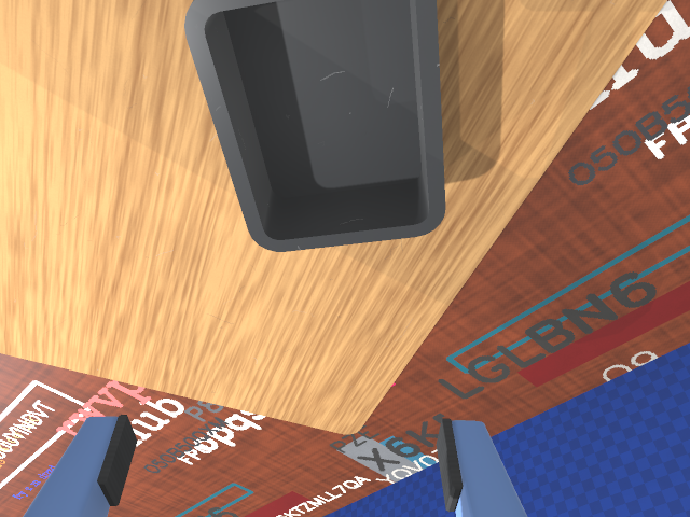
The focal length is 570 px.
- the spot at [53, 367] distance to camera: 37cm
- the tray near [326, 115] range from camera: 24.8cm
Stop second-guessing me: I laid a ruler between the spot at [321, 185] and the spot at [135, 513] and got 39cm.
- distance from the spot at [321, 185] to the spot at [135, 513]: 39cm
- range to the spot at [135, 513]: 50.3cm
